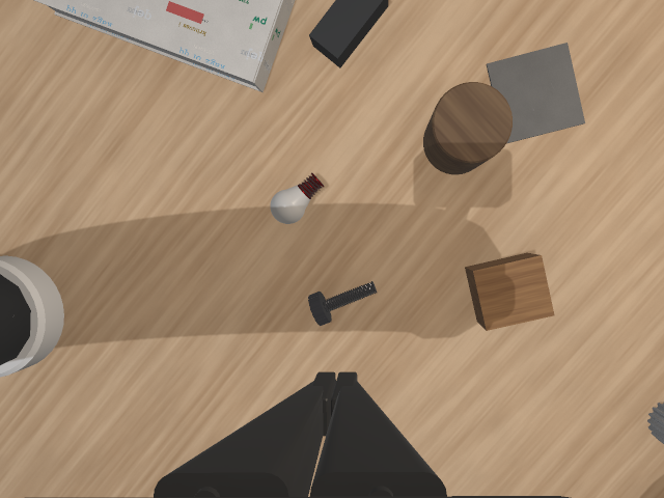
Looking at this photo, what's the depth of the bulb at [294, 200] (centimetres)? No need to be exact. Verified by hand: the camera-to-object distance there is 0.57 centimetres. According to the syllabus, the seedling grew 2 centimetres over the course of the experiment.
Roughly 28 centimetres. The 0.57 centimetres figure must have the wrong number or unit.
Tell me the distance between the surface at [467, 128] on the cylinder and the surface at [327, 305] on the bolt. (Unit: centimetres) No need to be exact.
15 centimetres
